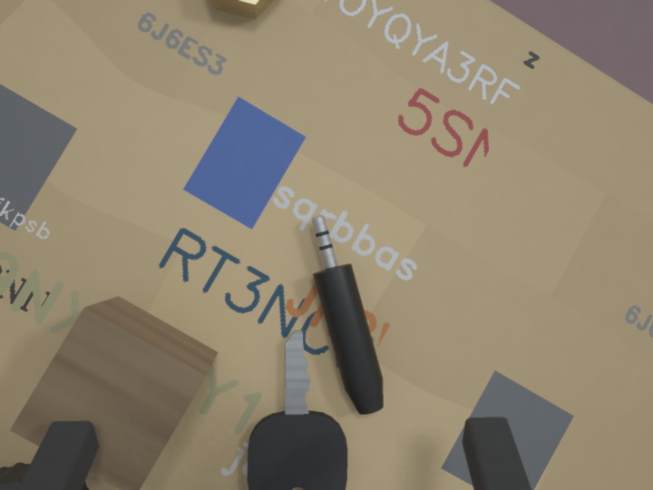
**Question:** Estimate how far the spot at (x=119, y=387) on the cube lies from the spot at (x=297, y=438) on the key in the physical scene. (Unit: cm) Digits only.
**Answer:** 5

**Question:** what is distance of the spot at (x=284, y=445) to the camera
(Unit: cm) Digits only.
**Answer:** 15.5

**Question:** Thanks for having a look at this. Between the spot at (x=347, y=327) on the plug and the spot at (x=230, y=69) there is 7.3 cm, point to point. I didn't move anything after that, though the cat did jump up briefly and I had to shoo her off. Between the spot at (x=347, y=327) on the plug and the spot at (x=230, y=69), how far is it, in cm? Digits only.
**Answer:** 7.3

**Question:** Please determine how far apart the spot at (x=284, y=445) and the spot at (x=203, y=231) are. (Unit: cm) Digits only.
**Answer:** 5.9

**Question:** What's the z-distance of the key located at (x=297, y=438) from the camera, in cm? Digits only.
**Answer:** 15.5

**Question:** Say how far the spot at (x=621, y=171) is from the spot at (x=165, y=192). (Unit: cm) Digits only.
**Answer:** 12.4

